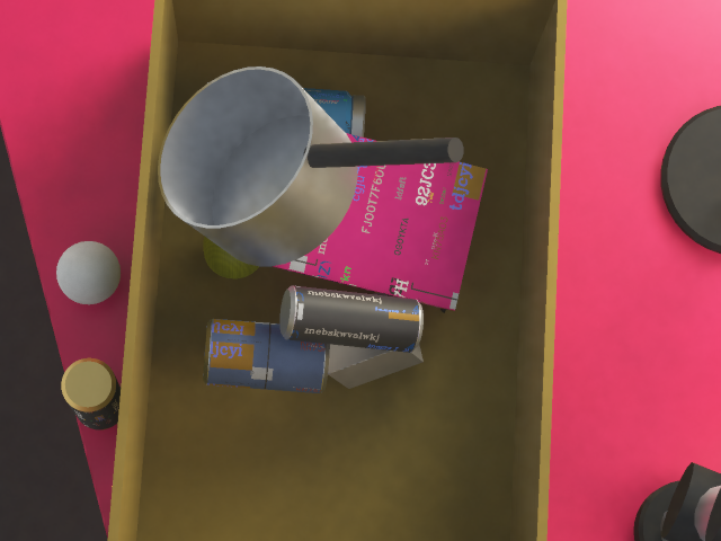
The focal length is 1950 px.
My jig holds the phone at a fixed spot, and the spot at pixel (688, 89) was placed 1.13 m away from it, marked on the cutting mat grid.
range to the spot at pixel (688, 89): 1.13 m.
